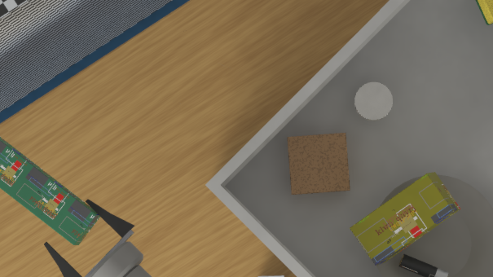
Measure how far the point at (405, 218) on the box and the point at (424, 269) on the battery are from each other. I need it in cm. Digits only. 12
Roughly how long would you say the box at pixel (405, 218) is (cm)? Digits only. 13
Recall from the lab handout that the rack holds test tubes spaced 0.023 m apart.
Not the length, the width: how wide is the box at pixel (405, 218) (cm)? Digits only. 6
